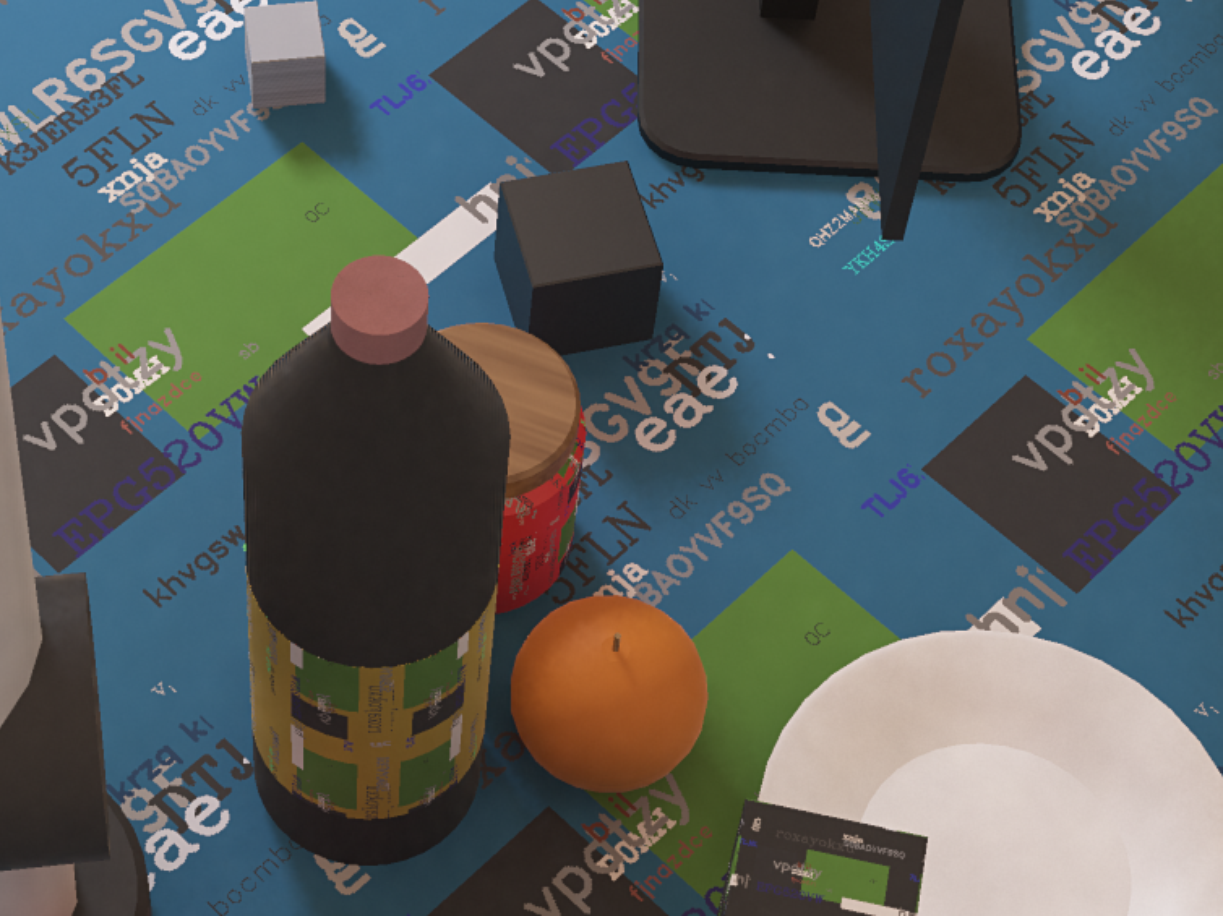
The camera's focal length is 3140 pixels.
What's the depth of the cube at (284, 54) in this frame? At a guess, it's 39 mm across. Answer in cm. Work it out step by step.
True span ~ 3.3 cm
Opposite edges: (247, 58), (323, 51)
Span in the image = sqrt((323 - 247)**2 + (58 - 51)**2) = 76 px
Depth = focal length * true span / span in the image = 3140 * 3.3 / 76 = 136.3 cm
